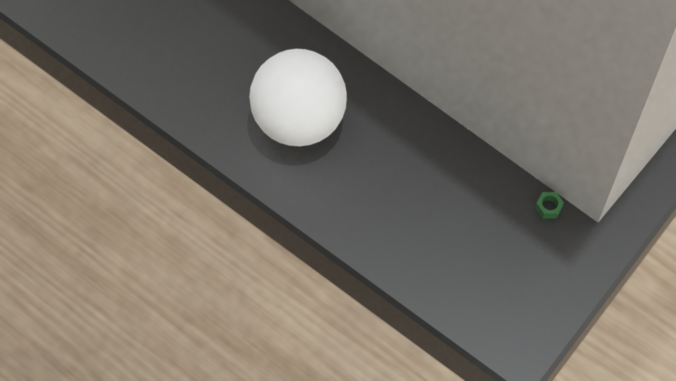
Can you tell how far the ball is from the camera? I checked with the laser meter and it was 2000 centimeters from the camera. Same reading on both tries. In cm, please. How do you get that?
2000 centimeters can't be right, so I'll go by the picture.
Actual size ≈ 3.9 cm
Edges: (249, 97), (346, 97)
Apparent size = 346 − 249 = 97 px
Focal length ≈ 1390 px
Depth = focal length × actual size / apparent size = 1390 × 3.9 / 97 = 55.9 cm
